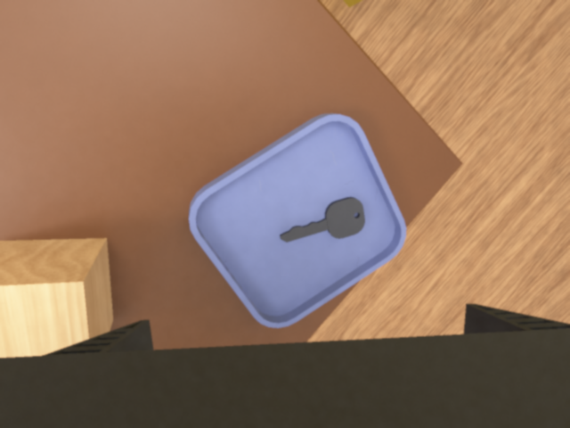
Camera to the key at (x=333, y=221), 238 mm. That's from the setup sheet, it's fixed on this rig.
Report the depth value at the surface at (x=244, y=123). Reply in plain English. The surface at (x=244, y=123) has a depth from the camera of 213 mm.
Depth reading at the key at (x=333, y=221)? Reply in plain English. The camera sees the key at (x=333, y=221) at a depth of 238 mm.
